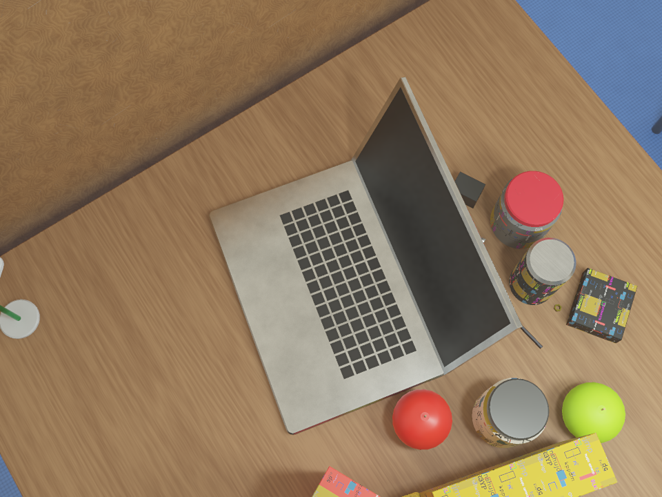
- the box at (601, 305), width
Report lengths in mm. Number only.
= 79
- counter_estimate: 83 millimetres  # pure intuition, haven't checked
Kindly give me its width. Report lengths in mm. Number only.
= 79
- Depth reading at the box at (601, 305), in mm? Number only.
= 1137
